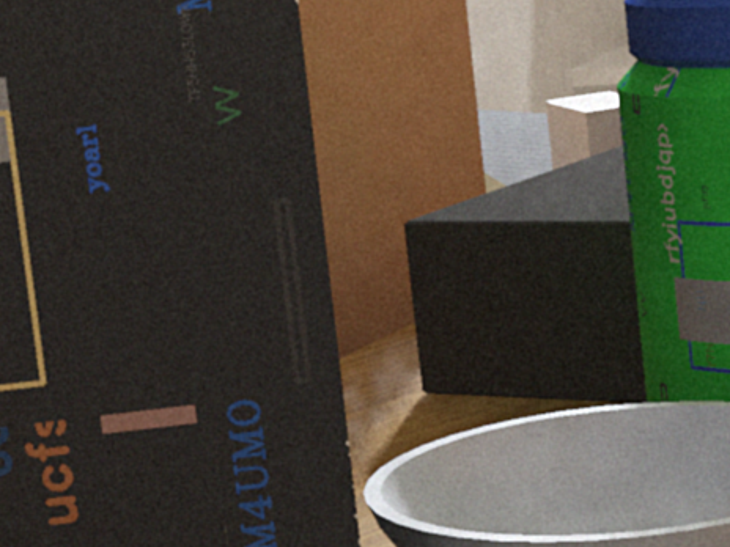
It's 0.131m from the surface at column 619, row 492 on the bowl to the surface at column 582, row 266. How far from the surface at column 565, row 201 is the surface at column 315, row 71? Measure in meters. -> about 0.097m
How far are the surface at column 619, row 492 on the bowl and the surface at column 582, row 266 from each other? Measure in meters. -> 0.131m
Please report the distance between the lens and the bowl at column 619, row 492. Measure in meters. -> about 0.607m
